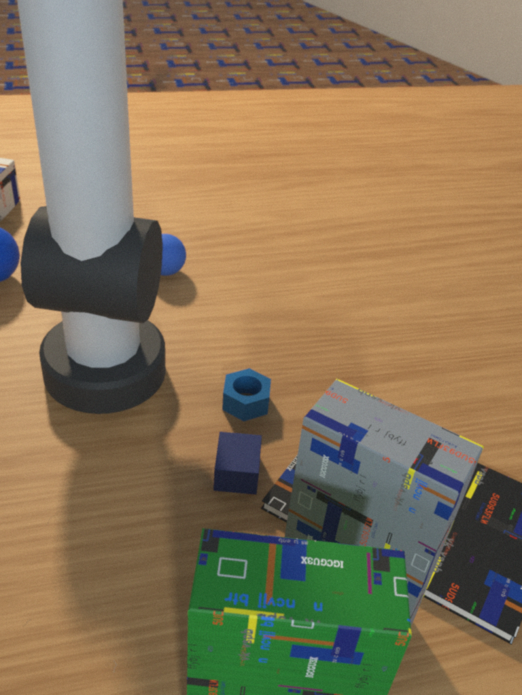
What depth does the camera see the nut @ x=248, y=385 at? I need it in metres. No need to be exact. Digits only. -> 0.62
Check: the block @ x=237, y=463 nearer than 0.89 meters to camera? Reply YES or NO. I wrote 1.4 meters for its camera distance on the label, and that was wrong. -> YES
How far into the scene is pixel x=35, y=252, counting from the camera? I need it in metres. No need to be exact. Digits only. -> 0.52
